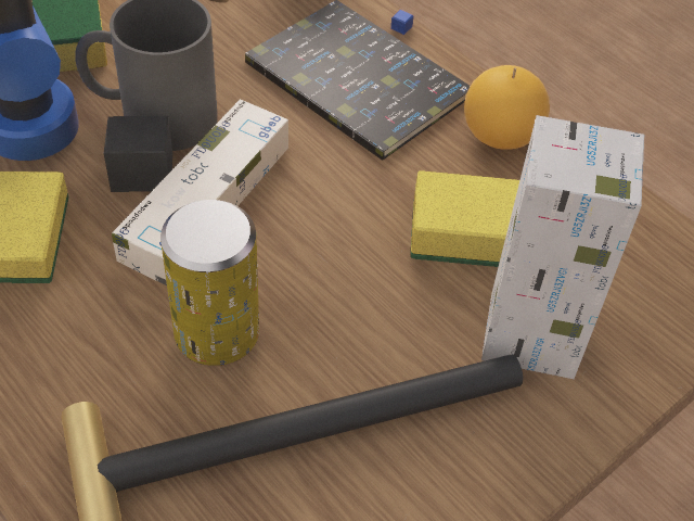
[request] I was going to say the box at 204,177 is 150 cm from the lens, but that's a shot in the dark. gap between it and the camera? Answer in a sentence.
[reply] It's about 86.9 cm away.
